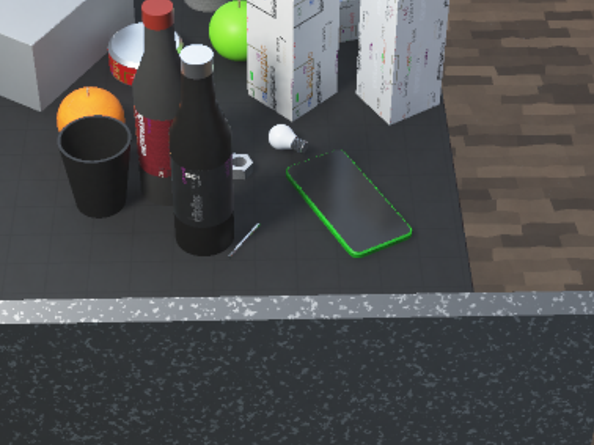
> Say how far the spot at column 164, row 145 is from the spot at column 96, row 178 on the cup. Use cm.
roughly 7.5 cm
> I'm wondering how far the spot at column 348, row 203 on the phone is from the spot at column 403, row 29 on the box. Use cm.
roughly 19.3 cm
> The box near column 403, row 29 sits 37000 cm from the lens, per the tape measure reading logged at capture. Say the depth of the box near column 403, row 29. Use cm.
37000 cm can't be right. It looks like about 159.4 cm.
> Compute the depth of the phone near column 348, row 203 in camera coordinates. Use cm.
roughly 157.5 cm
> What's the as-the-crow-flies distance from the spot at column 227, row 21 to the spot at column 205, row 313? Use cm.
roughly 83 cm
